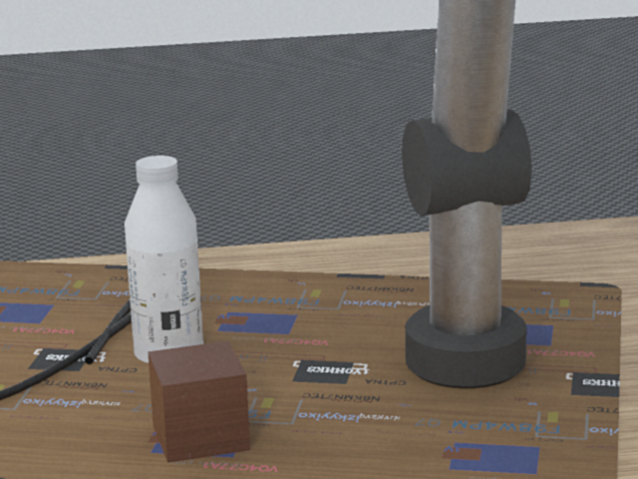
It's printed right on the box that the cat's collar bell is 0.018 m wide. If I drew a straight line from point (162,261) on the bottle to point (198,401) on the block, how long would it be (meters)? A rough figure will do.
Approximately 0.16 m.

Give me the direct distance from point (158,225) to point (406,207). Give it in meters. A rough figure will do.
Approximately 2.98 m.

